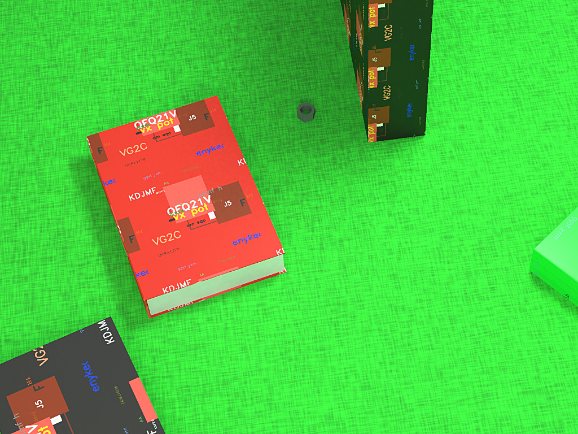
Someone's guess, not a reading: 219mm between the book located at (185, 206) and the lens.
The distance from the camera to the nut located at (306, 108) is 1290mm.
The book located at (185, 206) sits 1200mm from the camera.
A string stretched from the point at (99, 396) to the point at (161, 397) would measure 59mm.
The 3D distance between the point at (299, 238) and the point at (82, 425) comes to 264mm.
